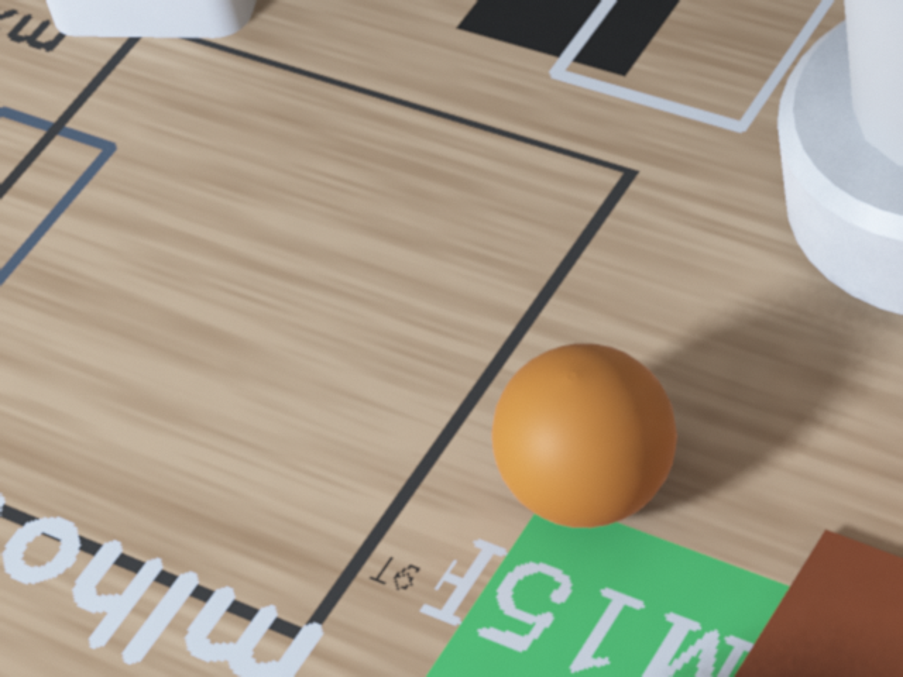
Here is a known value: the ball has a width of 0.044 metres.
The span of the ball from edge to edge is 0.044 metres.
